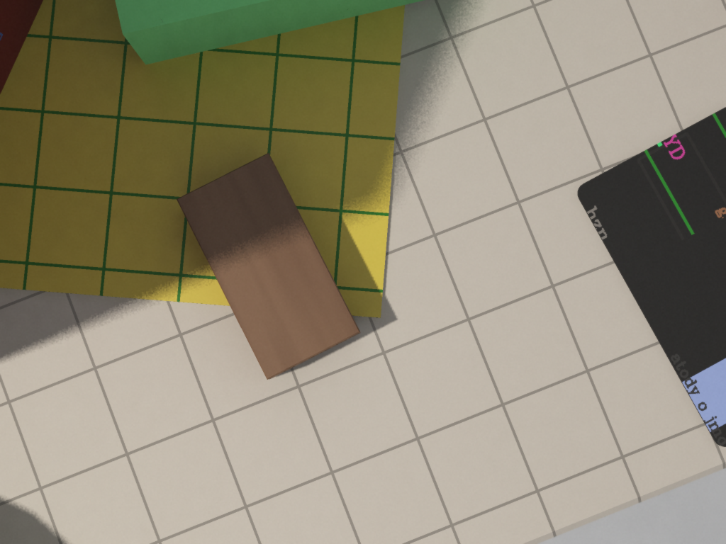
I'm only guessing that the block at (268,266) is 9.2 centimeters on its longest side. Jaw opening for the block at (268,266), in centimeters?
2.8 centimeters.
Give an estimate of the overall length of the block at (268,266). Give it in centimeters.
5.6 centimeters.
